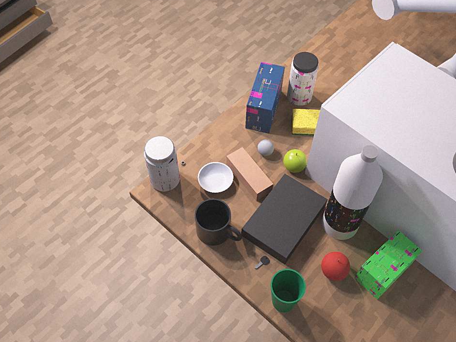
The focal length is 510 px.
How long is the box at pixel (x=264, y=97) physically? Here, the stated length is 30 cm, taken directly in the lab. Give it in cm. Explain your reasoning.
Physical size = 30.0 cm, as given
There's nothing to calculate: the length is 30.0 cm.
